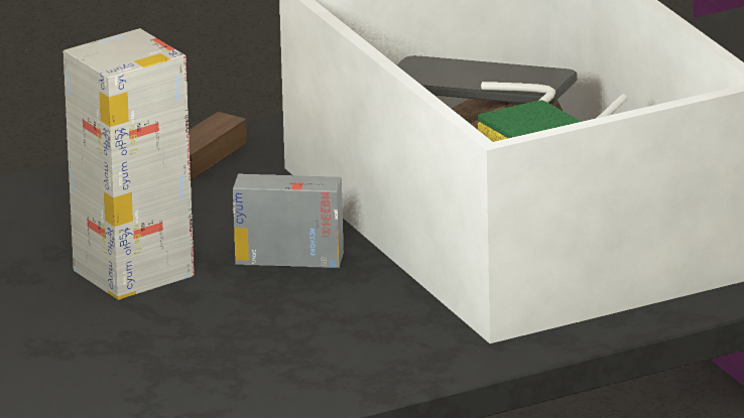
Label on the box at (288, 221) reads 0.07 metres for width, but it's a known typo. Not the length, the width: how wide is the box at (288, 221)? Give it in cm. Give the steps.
Depth ~ 508.7 cm
Opposite edges: (234, 221), (342, 221)
Span in the image = 342 - 234 = 108 px
Focal length ~ 6230 px
Physical span = depth * span in the image / focal length = 508.7 * 108 / 6230 = 8.8 cm
